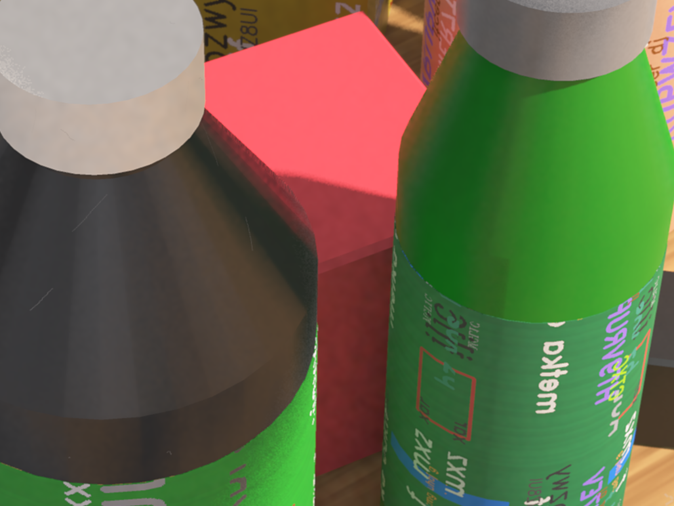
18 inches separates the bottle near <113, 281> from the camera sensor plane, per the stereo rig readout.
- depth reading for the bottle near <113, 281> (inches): 18
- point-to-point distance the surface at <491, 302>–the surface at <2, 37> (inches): 5
